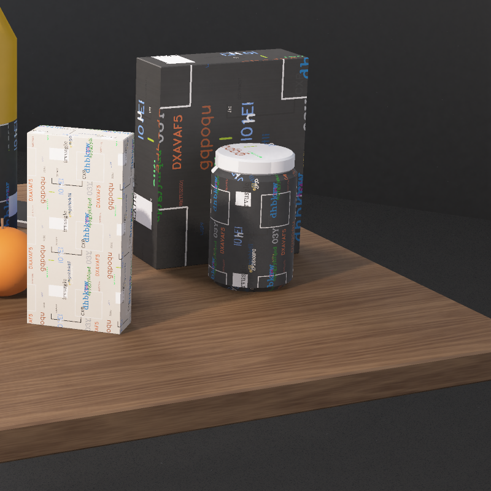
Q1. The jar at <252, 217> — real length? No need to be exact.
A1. 15cm.

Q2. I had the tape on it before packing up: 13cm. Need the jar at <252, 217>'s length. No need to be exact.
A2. 13cm.

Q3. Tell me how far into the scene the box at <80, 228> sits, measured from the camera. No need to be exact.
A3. 130cm.

